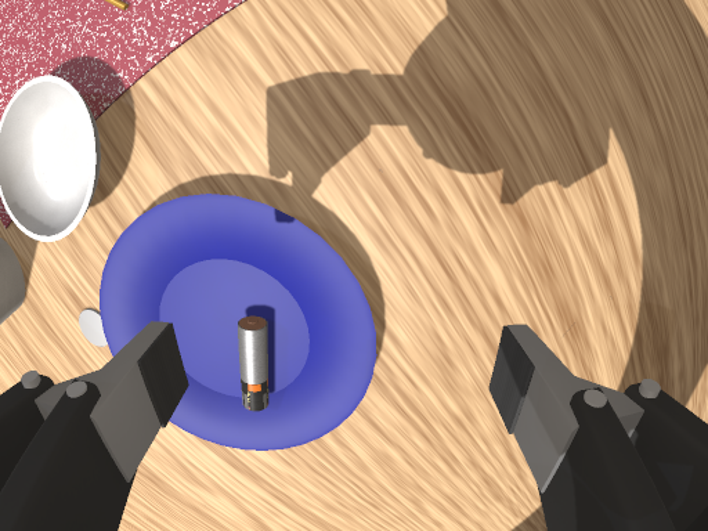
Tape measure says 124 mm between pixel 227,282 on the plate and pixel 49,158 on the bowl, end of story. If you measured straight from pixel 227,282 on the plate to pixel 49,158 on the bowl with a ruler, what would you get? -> 124 mm
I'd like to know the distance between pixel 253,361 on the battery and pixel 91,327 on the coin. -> 112 mm
